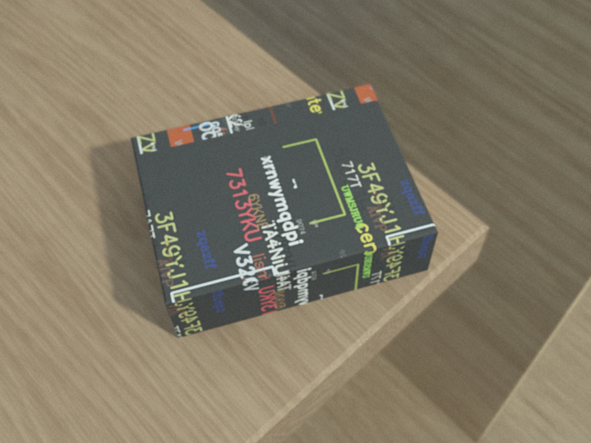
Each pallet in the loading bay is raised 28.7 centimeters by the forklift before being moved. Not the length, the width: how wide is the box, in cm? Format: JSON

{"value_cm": 9.4}

